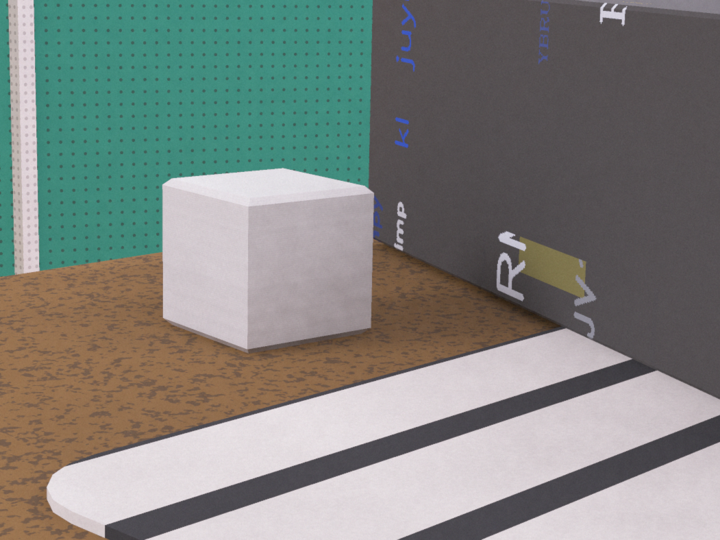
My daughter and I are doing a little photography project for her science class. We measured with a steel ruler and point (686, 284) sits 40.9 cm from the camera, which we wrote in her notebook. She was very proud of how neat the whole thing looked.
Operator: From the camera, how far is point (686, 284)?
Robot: 40.9 cm
